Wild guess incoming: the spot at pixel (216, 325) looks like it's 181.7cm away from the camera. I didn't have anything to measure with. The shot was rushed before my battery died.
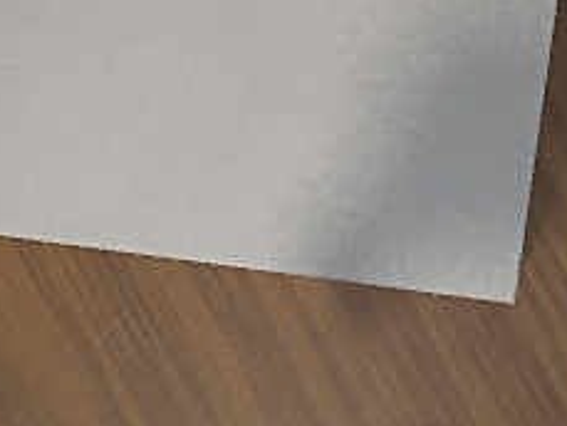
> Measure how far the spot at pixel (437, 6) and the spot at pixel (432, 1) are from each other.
Approximately 0.2cm.
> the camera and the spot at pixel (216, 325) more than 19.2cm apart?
Yes
